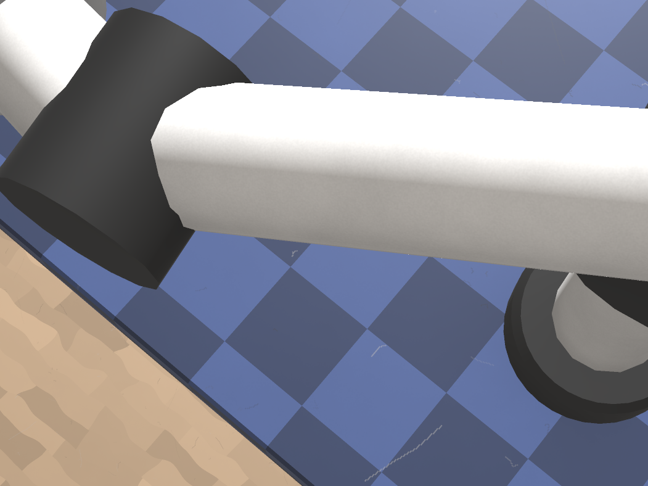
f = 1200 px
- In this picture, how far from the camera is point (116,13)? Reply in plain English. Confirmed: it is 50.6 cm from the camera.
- It's 50.6 cm.
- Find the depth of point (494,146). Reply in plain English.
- It's 42.6 cm away.
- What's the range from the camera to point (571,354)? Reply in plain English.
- It's 65.3 cm away.
